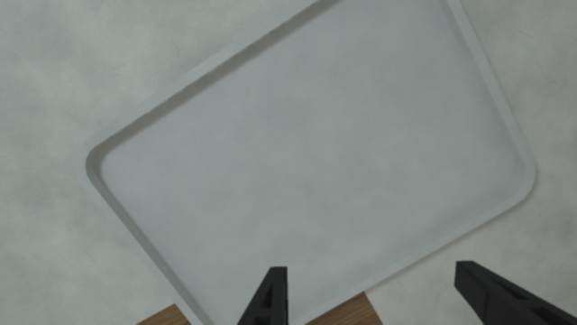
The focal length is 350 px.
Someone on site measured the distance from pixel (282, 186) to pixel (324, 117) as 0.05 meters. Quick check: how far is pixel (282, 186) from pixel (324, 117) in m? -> 0.05 meters.
